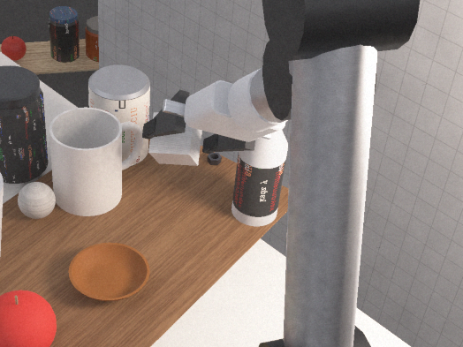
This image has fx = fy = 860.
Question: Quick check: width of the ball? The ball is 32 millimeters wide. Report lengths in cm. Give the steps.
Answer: Actual size ~ 3.2 cm, as given
So the width is 3.2 cm.
